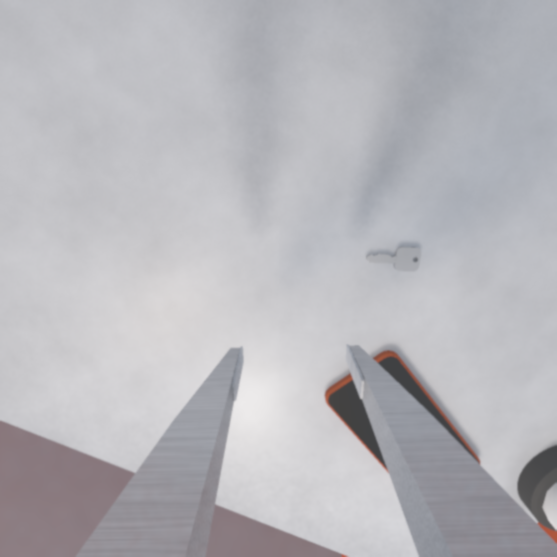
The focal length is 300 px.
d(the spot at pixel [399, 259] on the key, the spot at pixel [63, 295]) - 27 centimetres
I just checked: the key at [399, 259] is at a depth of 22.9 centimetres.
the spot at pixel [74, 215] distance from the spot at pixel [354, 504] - 35.9 centimetres
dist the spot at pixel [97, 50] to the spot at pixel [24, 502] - 53.4 centimetres
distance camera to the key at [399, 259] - 22.9 centimetres
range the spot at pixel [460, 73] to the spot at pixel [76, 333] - 34.2 centimetres
